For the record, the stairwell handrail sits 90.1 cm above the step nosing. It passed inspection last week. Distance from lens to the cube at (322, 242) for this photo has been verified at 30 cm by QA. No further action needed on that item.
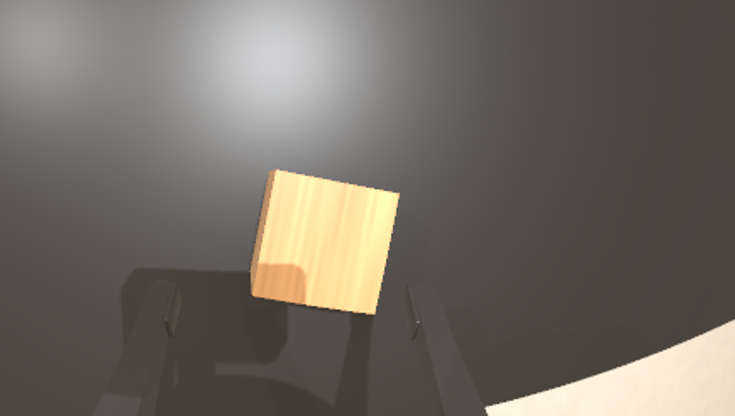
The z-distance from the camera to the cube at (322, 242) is 30 cm.
